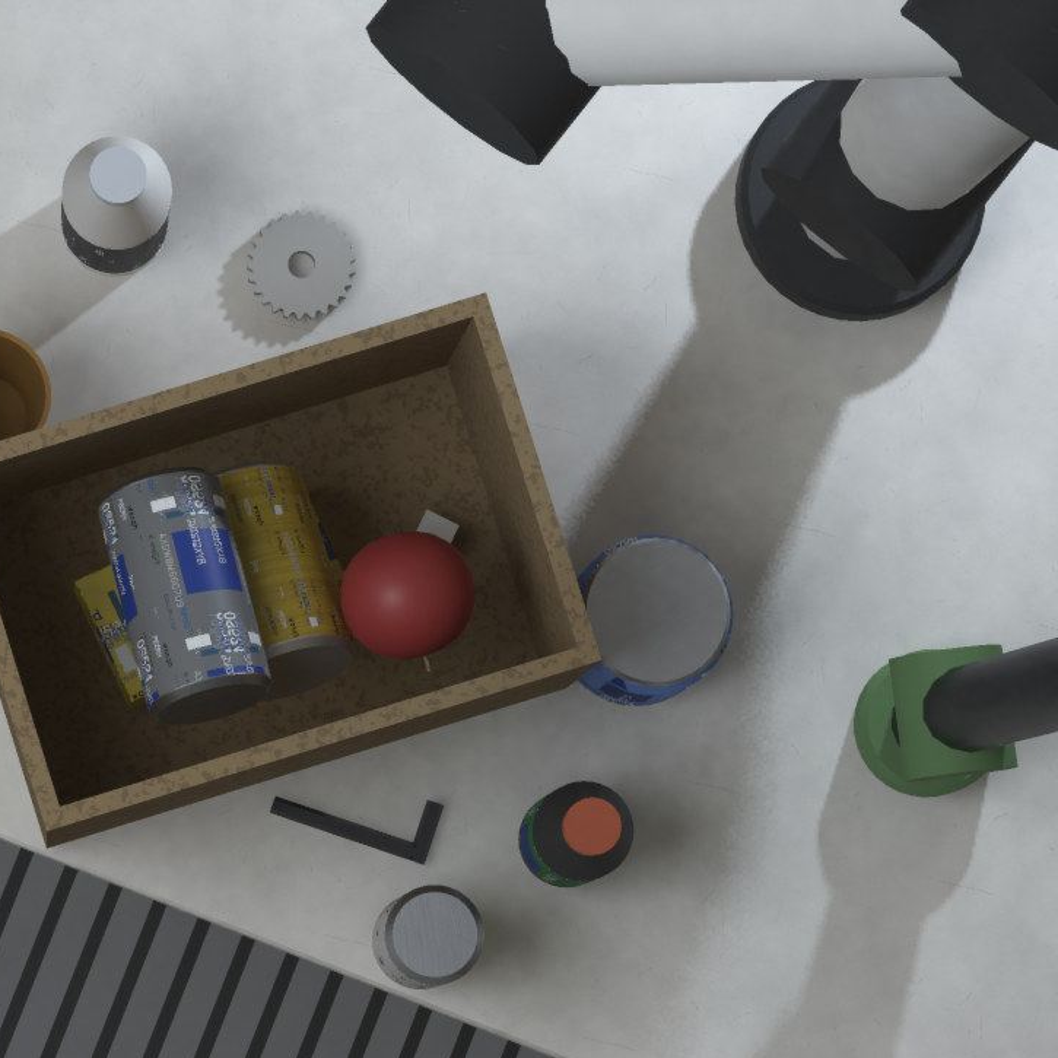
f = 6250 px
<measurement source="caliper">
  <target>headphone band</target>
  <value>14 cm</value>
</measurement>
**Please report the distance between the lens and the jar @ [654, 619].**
Maybe 333 cm.

